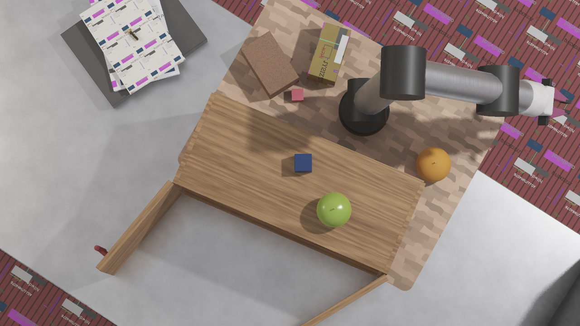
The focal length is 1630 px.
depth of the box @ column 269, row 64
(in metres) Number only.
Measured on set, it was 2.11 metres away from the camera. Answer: 2.11
